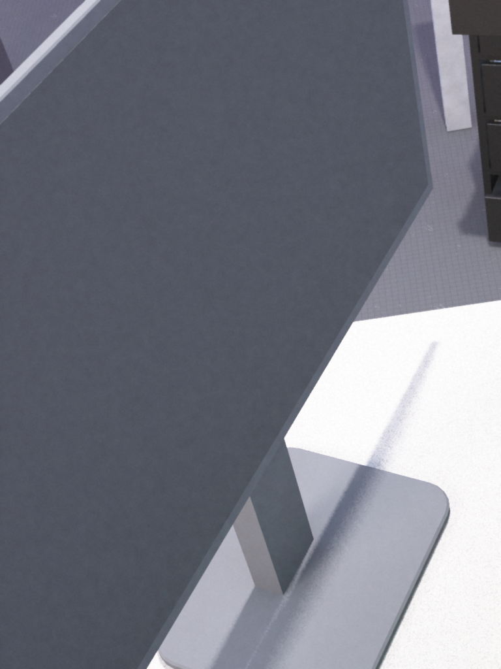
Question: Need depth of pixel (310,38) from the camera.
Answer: 781 mm

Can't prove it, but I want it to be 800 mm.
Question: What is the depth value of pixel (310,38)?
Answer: 781 mm

